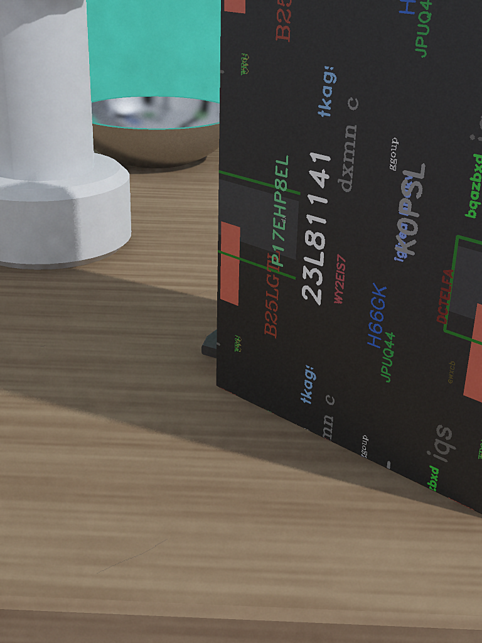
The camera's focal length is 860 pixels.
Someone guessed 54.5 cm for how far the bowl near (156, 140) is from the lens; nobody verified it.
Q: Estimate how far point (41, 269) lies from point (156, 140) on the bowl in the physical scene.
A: about 14.5 cm
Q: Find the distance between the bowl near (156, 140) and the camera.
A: about 47.7 cm
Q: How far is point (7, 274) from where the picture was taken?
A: about 35.5 cm
